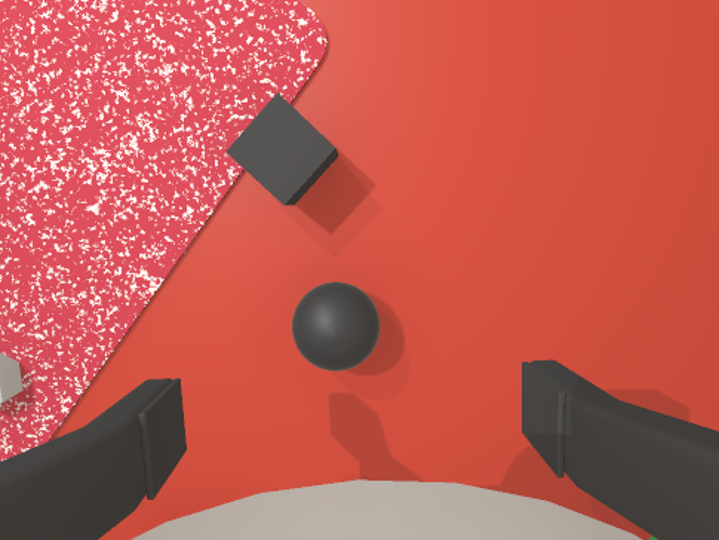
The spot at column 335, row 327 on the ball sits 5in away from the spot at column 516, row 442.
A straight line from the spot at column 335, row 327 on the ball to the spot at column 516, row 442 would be 5in long.
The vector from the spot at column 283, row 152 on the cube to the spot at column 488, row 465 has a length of 7.6in.
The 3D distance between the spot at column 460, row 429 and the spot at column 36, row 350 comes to 8.8in.
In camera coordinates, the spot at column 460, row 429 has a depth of 9.6in.
